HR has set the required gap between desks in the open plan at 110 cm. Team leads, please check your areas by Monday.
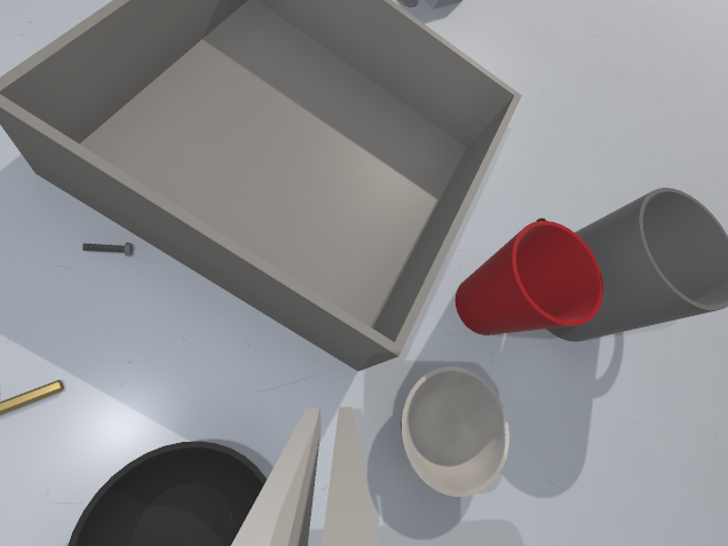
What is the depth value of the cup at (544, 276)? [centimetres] 31.3 cm
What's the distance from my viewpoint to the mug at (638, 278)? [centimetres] 27 cm
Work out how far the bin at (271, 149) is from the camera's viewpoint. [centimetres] 32.4 cm
